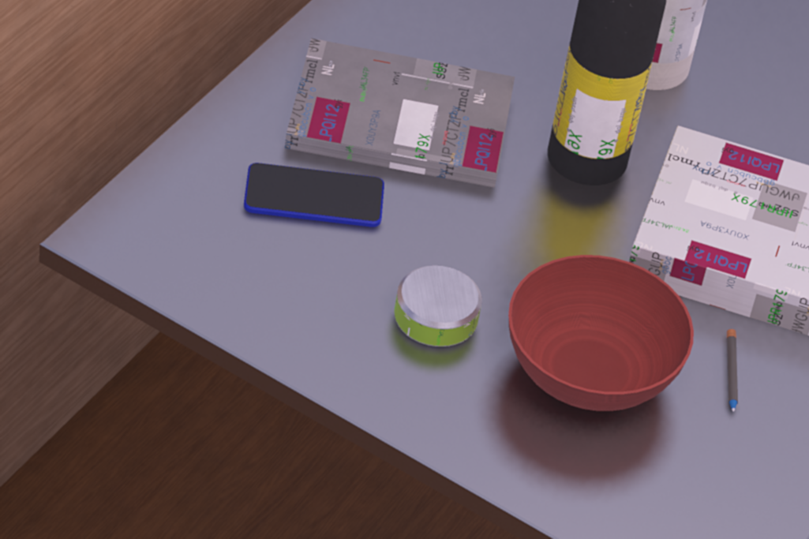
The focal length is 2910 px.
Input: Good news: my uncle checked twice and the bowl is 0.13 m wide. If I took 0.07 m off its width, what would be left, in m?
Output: 0.06
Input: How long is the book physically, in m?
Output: 0.16
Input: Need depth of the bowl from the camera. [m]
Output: 2.11
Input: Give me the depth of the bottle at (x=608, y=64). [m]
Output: 2.13
